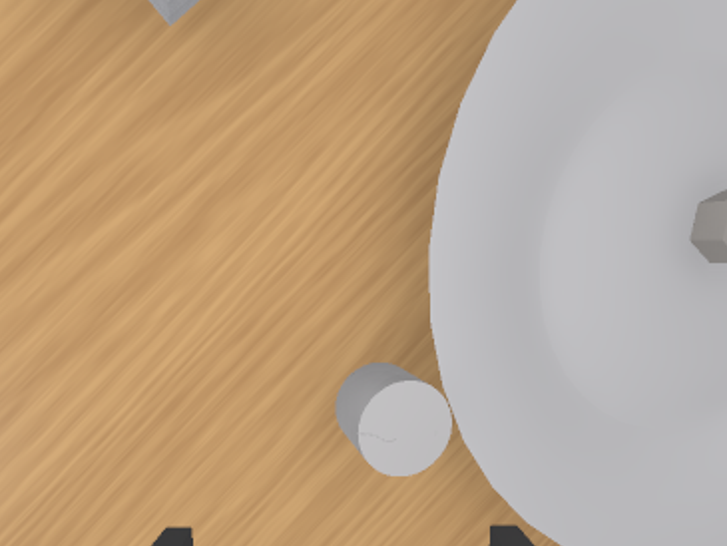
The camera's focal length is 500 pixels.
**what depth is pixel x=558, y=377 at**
20.2 cm

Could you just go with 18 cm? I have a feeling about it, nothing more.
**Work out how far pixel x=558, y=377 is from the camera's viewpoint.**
20.2 cm

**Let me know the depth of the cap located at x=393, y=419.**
15.6 cm

